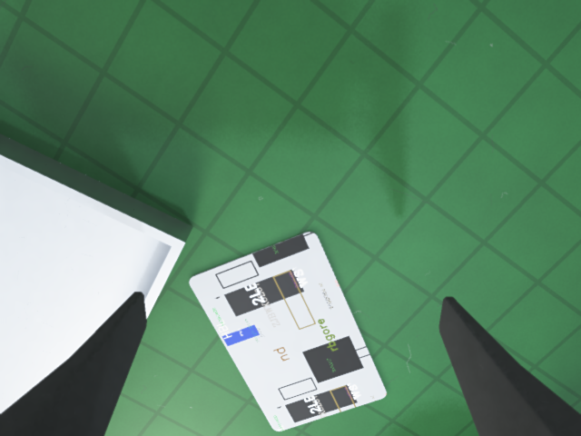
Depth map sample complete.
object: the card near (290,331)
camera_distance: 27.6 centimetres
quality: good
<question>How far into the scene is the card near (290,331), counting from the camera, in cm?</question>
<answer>The camera is 27.6 centimeters from the card near (290,331).</answer>
